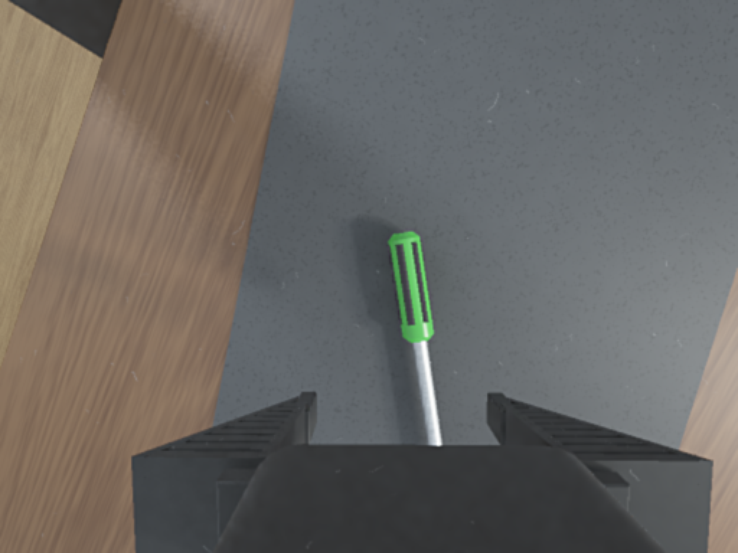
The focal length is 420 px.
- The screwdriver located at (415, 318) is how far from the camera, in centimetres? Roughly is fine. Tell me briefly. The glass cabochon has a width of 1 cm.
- The screwdriver located at (415, 318) is at a depth of 21 cm.
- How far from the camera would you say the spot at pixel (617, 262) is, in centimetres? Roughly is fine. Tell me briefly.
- In camera coordinates, the spot at pixel (617, 262) has a depth of 22 cm.
